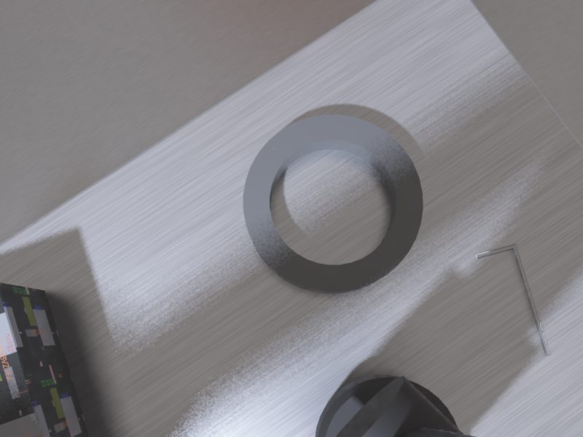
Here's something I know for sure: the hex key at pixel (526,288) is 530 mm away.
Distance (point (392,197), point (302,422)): 171 mm
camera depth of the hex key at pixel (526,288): 530 mm
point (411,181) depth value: 516 mm
